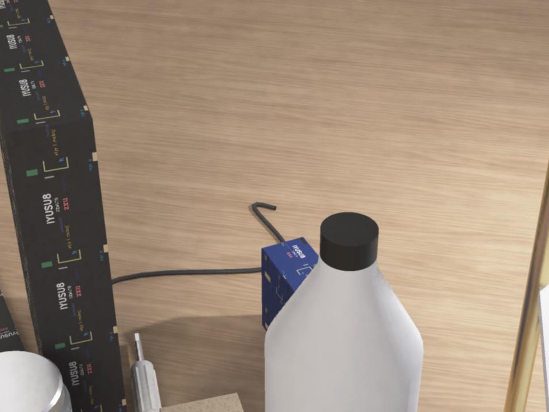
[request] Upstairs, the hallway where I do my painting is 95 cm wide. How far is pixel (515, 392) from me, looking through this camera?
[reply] I'd say 76.3 cm.
